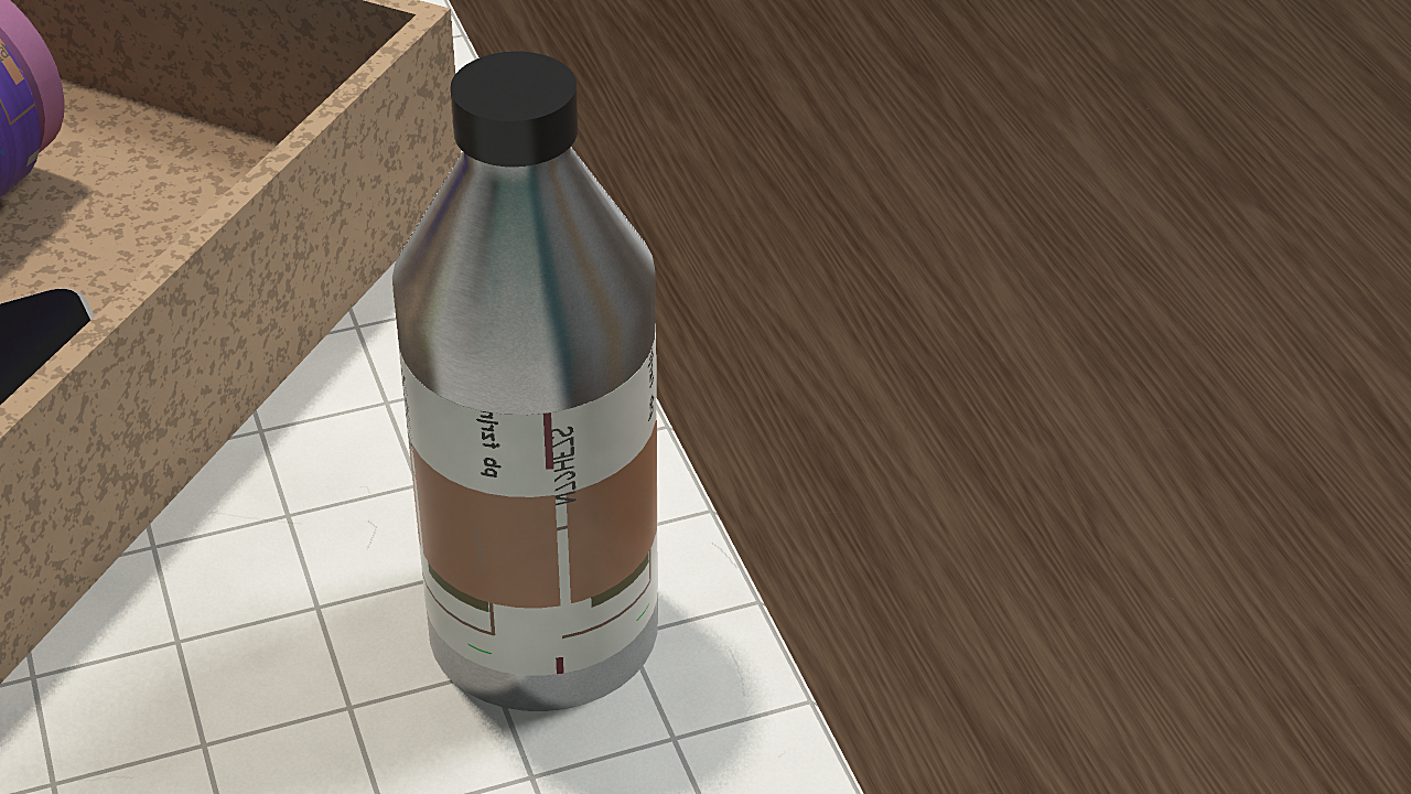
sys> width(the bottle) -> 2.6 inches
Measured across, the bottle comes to 2.6 inches.
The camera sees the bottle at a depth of 22.8 inches.
